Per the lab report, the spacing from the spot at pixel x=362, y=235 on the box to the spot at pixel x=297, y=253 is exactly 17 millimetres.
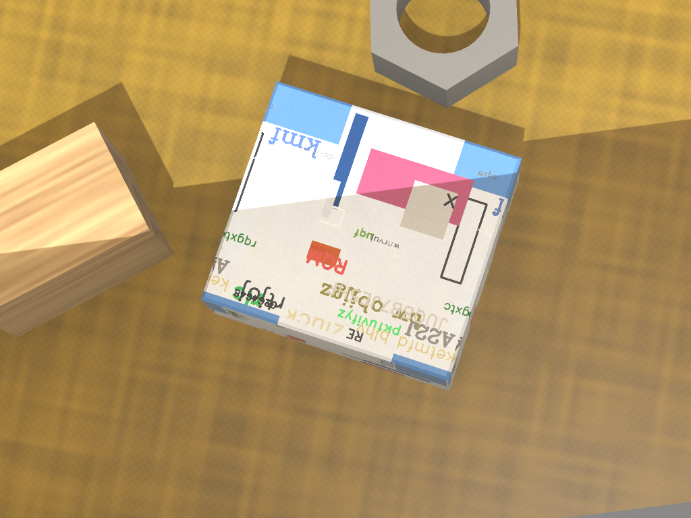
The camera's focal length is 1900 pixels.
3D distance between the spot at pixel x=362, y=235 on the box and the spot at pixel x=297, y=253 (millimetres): 17
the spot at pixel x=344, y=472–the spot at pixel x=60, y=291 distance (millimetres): 88
